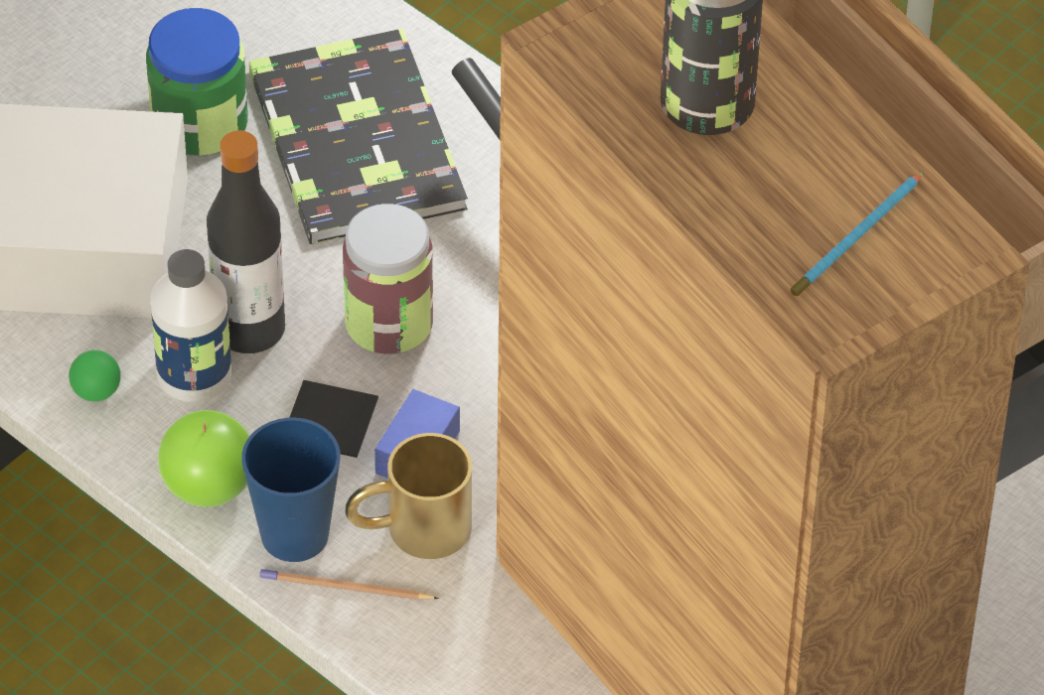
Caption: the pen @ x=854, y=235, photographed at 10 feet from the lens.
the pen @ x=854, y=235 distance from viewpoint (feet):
10
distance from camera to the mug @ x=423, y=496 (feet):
11.7
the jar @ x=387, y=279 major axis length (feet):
0.4
